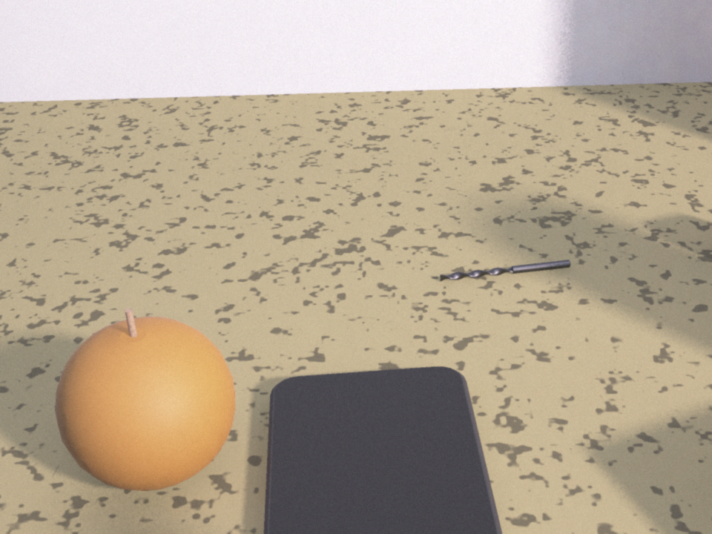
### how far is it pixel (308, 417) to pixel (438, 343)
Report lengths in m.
0.078 meters

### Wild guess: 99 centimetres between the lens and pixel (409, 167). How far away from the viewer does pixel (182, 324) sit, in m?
0.354 meters

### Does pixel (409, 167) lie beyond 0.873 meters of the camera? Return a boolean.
false

